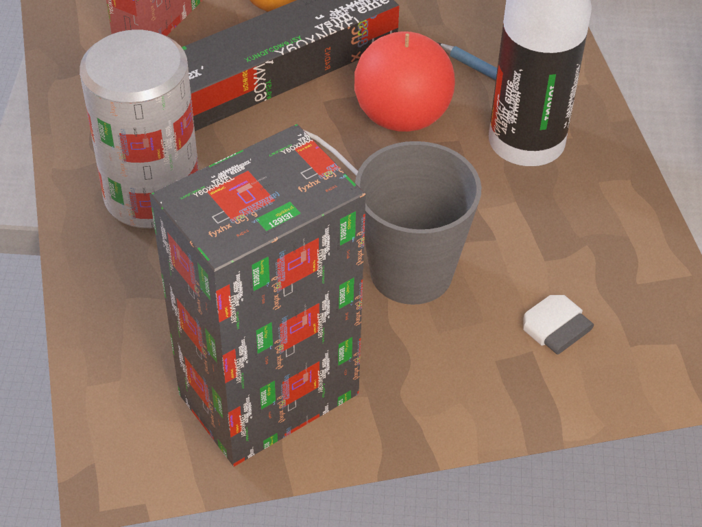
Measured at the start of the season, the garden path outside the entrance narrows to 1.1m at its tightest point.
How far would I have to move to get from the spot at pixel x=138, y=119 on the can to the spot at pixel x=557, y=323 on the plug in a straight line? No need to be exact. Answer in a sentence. The spot at pixel x=138, y=119 on the can and the spot at pixel x=557, y=323 on the plug are 0.29m apart.
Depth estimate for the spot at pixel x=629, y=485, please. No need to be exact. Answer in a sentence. In camera coordinates, the spot at pixel x=629, y=485 has a depth of 1.55m.
